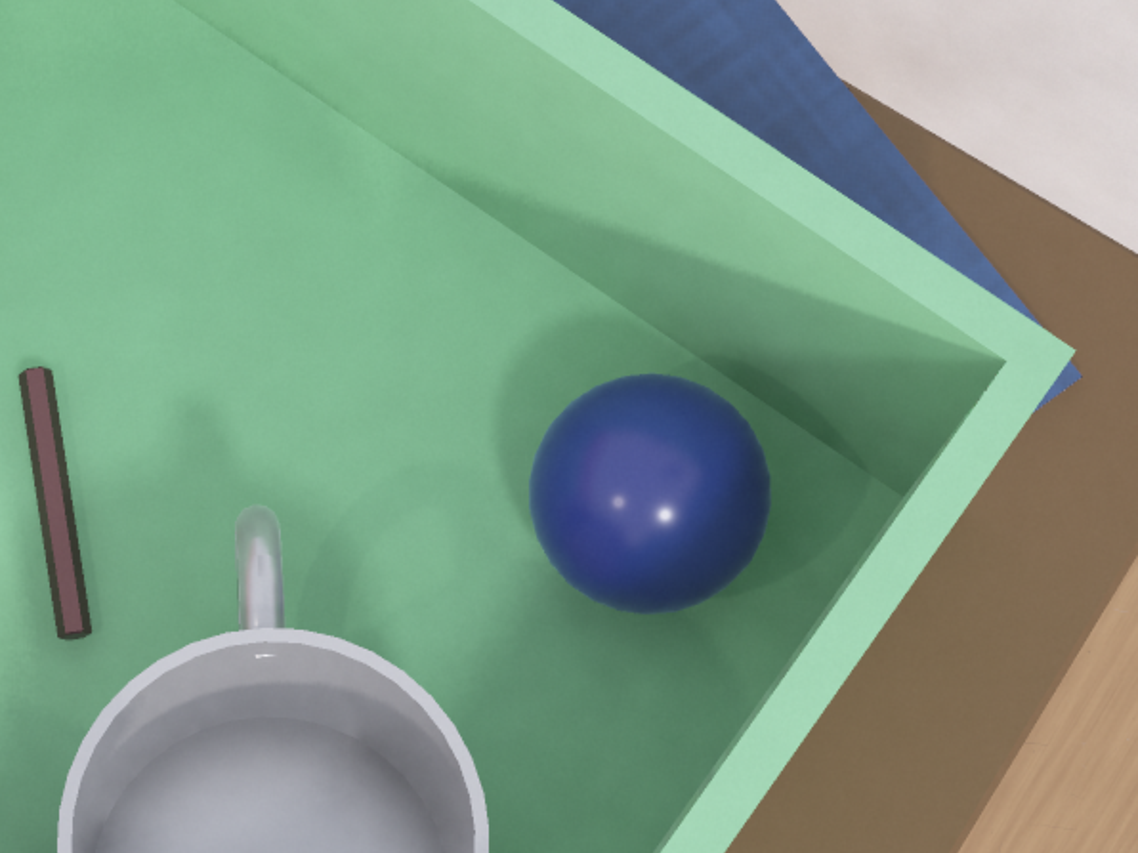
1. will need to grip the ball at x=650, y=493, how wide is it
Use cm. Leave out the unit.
5.5
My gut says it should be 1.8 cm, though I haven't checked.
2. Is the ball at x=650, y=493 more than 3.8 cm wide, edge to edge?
yes
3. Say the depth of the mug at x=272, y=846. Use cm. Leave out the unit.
82.3
